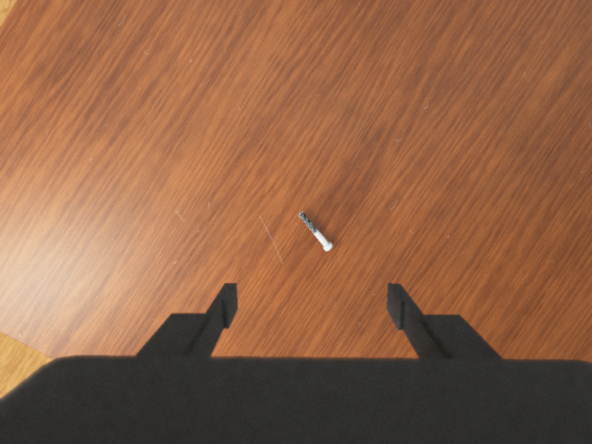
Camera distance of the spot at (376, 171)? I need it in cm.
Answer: 29.8 centimeters
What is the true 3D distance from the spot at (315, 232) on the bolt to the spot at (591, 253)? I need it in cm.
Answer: 29 centimeters
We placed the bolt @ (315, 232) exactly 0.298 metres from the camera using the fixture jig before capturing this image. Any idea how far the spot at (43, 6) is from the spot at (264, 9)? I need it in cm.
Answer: 18.8 centimeters
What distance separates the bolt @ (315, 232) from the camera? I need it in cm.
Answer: 29.8 centimeters
